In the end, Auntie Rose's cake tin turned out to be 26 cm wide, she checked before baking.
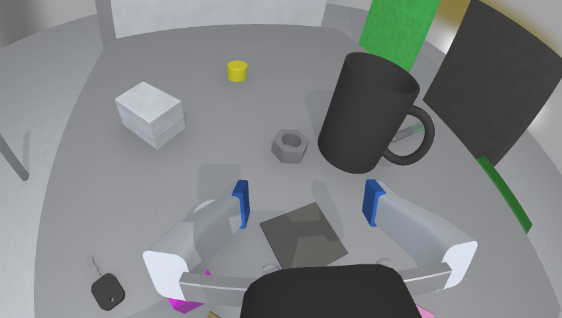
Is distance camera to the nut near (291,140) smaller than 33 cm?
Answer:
yes
